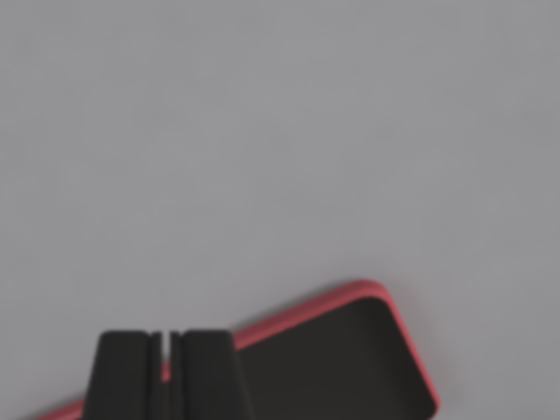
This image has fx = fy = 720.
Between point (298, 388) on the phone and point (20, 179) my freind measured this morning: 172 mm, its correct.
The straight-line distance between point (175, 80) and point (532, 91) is 145 mm.
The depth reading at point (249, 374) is 353 mm.
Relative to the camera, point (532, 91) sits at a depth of 311 mm.
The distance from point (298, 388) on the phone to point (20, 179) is 172 mm.
